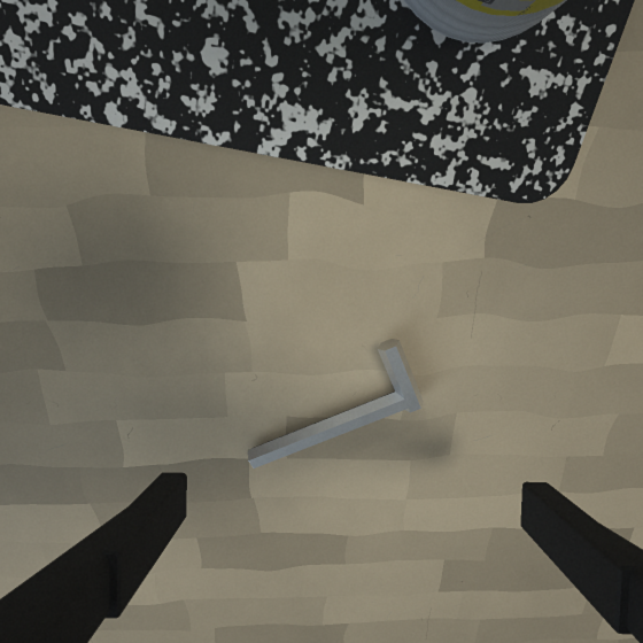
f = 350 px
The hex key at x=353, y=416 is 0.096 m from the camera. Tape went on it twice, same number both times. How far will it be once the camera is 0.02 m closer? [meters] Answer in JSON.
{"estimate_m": 0.076}
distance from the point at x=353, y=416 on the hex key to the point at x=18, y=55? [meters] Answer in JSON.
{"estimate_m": 0.11}
